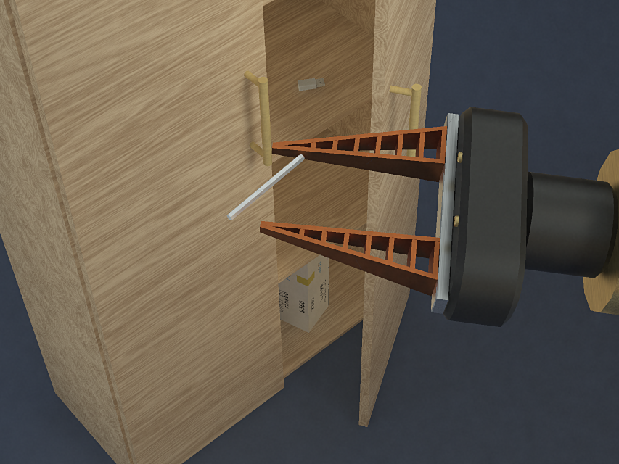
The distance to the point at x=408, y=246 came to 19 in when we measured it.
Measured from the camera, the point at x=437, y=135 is 20 in away.
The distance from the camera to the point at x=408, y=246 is 19 in.
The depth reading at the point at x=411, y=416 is 66.6 in.
